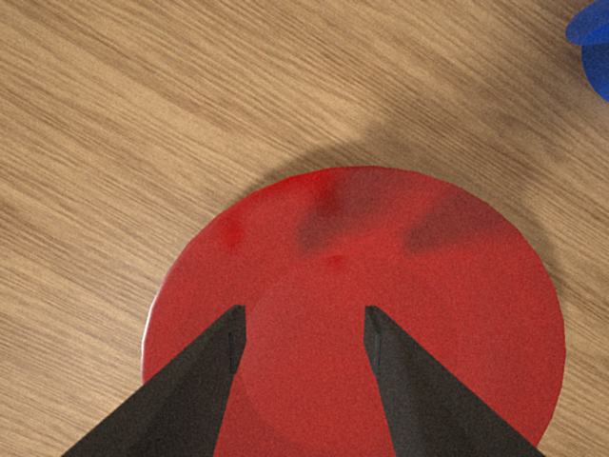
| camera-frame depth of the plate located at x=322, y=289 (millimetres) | 184 |
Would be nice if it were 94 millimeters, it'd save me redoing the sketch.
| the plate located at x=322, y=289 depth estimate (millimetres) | 184 |
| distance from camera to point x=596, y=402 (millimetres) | 207 |
